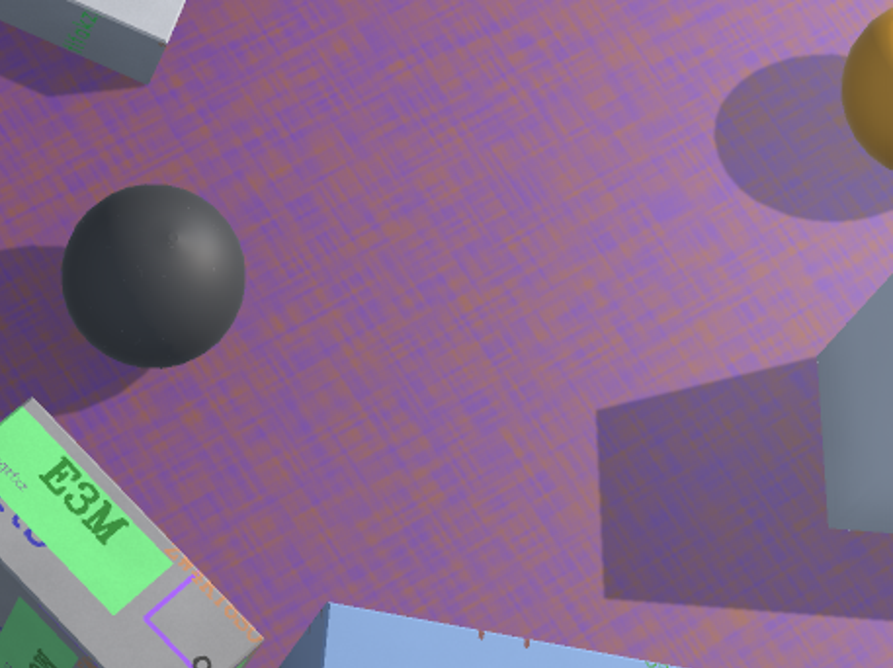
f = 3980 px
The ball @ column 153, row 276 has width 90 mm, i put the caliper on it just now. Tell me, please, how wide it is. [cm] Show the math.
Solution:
True size ≈ 9.0 cm (given)
No estimate is needed, so the answer is 9.0 cm.
